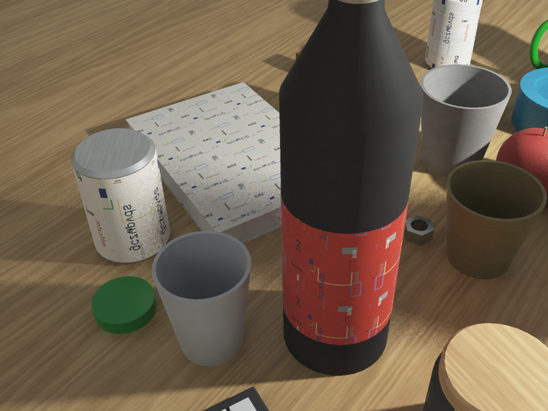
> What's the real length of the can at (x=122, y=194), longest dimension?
4.9 in
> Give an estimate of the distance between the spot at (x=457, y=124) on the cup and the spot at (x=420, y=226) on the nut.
4.3 in
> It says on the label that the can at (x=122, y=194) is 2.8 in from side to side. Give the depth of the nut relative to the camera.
24.5 in
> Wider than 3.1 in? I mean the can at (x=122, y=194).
No
